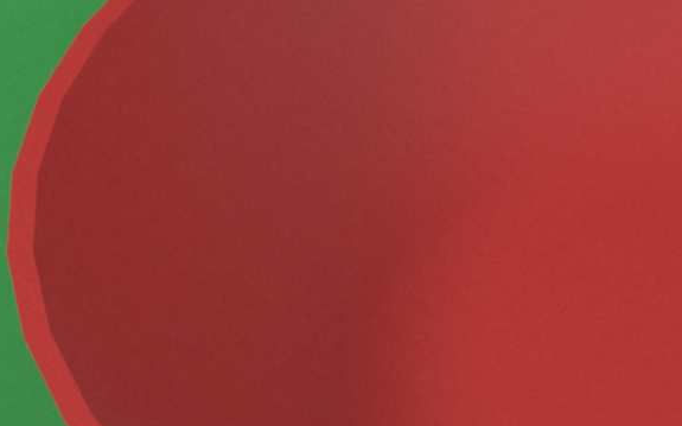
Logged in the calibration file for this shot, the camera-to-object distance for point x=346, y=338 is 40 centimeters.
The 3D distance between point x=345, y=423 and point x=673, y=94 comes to 7.4 centimeters.
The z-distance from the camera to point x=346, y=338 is 40 centimeters.
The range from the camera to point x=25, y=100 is 44.5 centimeters.
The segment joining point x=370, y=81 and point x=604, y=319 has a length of 4.7 centimeters.
